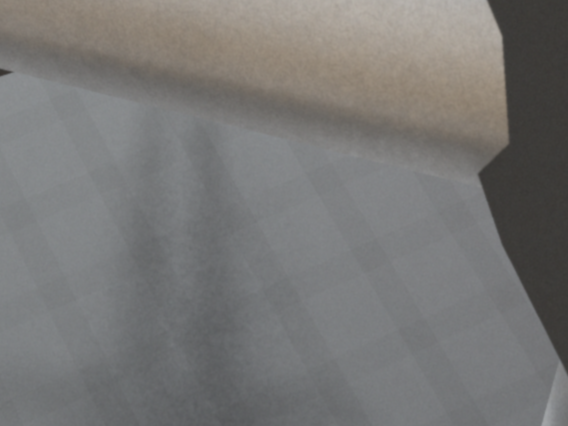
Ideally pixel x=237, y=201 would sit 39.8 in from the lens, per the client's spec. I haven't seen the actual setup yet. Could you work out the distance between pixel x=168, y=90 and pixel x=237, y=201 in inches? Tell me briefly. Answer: Close to 14.7 in.
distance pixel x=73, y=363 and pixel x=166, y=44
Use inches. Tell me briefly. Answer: Roughly 14.5 in.
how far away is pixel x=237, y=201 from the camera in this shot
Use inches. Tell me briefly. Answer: Estimated at 27.9 in.
